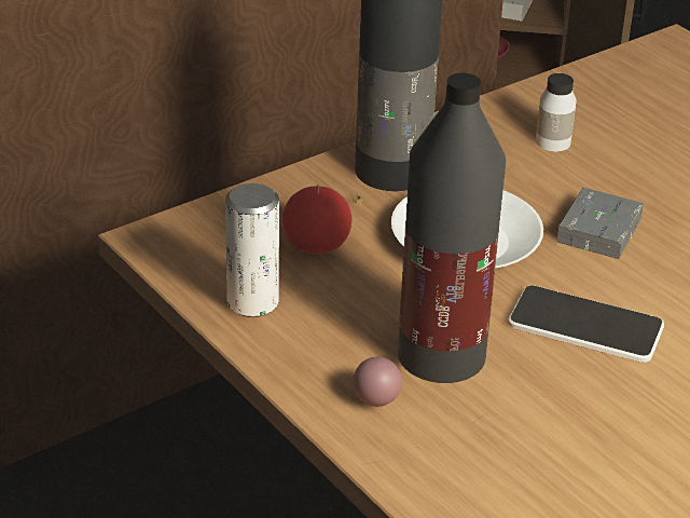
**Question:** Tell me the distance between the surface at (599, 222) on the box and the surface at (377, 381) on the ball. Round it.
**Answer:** 38 centimeters

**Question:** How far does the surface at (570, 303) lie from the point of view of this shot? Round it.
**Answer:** 167 centimeters

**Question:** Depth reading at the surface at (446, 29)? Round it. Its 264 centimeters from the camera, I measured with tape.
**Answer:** 264 centimeters

